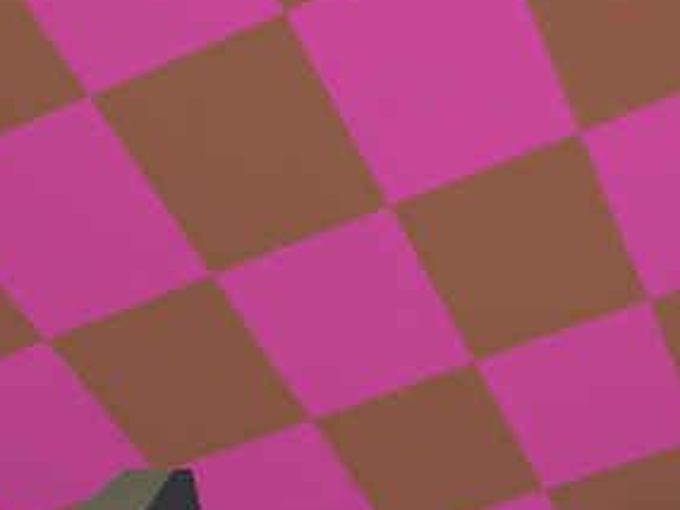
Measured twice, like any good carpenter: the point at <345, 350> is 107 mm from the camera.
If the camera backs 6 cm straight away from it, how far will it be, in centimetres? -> 16.7 cm.
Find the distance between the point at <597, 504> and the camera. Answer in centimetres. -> ~11.1 cm.
